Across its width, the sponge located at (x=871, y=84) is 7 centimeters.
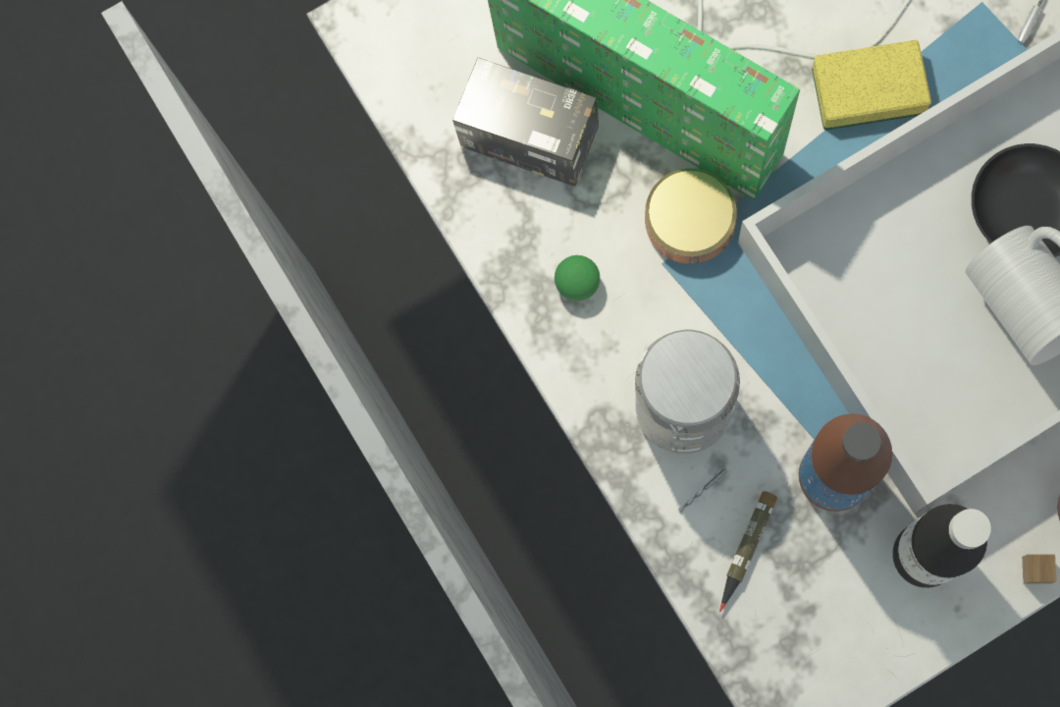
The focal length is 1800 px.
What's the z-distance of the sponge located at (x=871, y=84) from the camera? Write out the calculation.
True size: about 7.0 cm (given)
Edge pixels: (865, 48), (877, 122)
Size in pixels = sqrt((877 - 865)^2 + (122 - 48)^2) = 75 px
Depth = focal length * true size / size in pixels = 1800 * 7.0 / 75 = 168.0 cm
